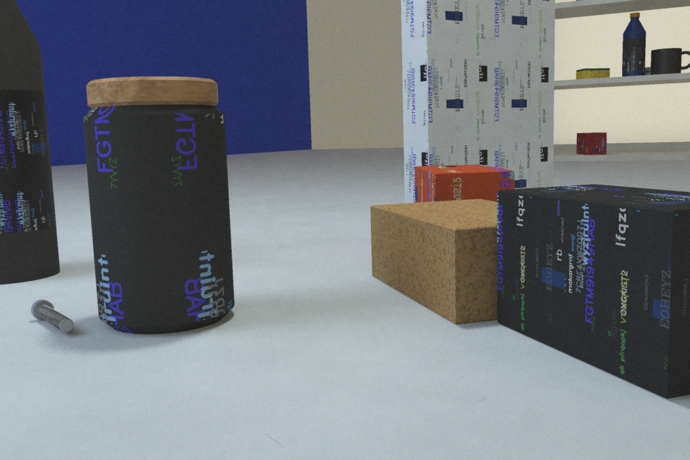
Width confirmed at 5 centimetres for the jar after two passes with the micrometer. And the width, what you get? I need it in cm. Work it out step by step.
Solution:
True size ≈ 5.0 cm (as stated)
So the width is 5.0 cm.
